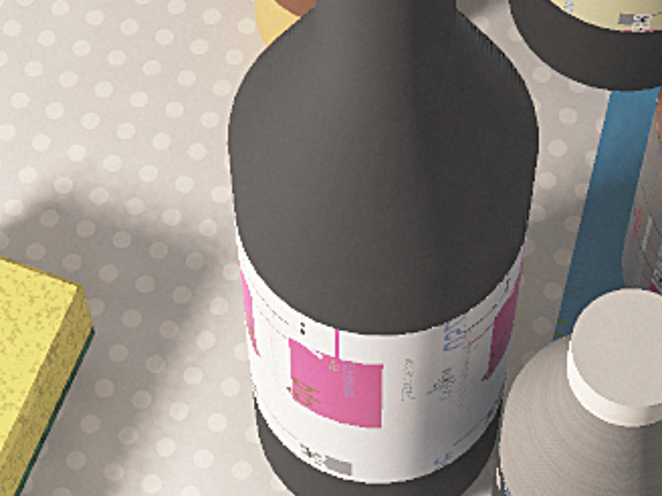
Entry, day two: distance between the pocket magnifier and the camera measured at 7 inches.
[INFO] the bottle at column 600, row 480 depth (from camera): 23.9 inches
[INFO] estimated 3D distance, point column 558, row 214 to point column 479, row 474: 3.7 inches
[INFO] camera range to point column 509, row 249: 23.9 inches
